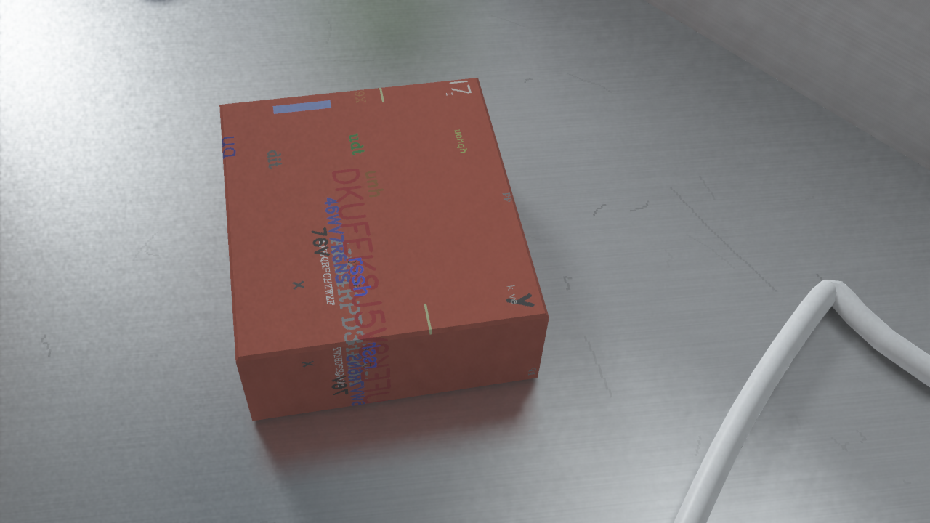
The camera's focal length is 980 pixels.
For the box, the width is 0.07 m.
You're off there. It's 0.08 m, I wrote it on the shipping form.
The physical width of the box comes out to 0.08 m.
